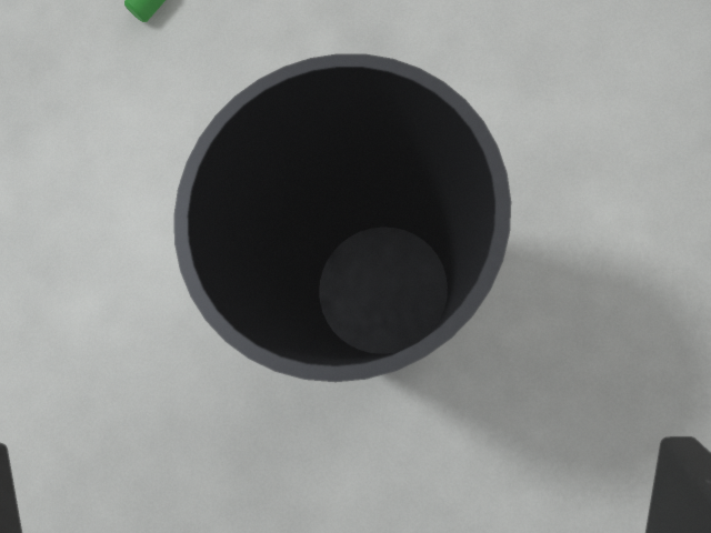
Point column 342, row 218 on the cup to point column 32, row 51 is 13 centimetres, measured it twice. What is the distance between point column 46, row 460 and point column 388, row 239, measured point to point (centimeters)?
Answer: Around 11.9 centimetres.
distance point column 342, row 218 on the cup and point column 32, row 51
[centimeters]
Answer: 13 centimetres.
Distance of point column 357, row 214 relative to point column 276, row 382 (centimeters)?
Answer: Around 5.3 centimetres.
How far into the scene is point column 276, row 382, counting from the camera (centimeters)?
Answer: Around 19.5 centimetres.
